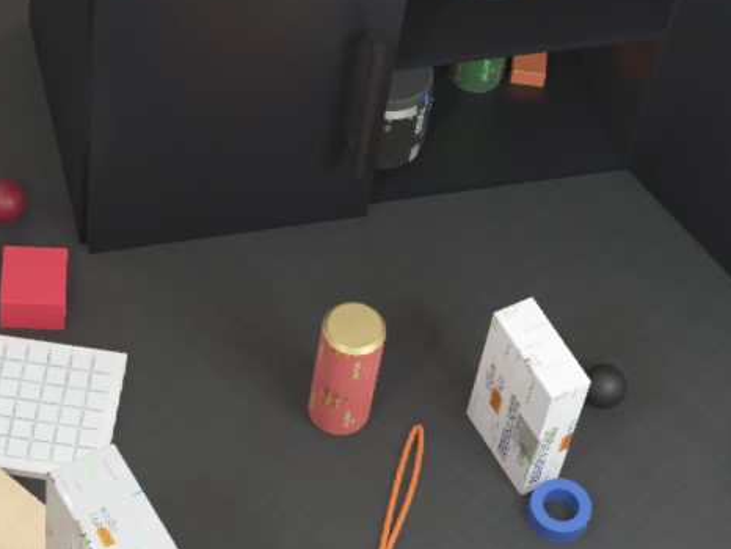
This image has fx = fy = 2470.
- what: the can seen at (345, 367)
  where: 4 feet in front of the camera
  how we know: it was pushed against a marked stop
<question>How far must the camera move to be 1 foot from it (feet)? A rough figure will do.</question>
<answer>That would be 3 feet.</answer>
